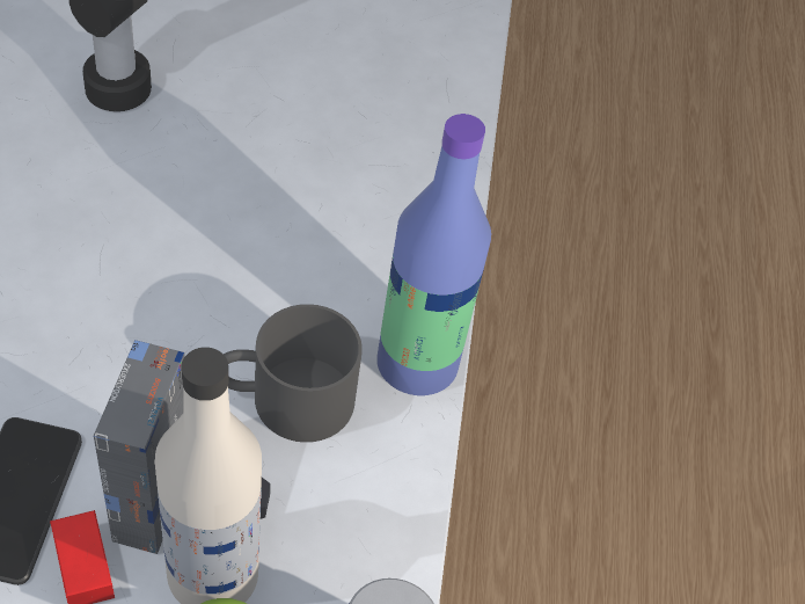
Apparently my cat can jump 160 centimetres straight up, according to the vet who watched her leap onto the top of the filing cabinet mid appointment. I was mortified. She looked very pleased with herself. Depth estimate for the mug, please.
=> 116.3 centimetres
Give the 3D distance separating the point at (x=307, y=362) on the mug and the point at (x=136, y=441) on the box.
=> 28.7 centimetres
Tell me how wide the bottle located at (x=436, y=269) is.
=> 7.3 centimetres
